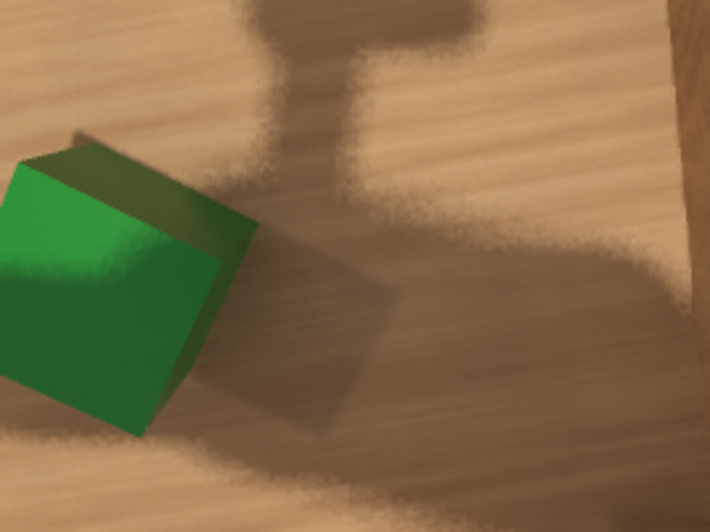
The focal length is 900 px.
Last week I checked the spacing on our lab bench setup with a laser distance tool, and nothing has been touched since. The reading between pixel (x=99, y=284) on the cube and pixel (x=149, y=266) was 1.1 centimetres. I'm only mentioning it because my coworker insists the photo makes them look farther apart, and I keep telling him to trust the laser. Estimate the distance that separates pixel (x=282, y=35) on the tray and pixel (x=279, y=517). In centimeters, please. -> 12.4
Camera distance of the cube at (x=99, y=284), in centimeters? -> 18.5
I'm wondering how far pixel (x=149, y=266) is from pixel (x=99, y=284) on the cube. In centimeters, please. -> 1.1
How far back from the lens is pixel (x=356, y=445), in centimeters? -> 23.5
